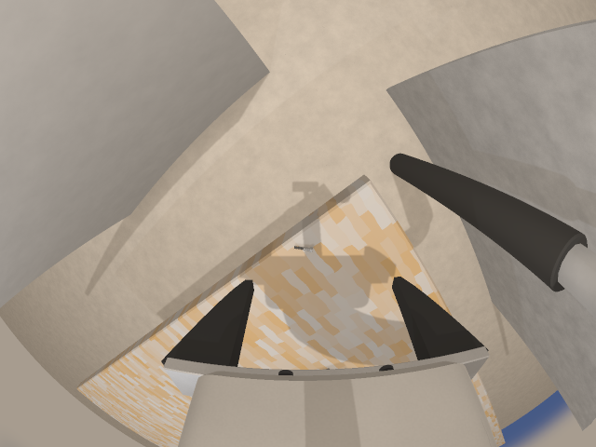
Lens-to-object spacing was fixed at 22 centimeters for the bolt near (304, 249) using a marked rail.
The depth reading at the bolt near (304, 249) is 22 centimeters.
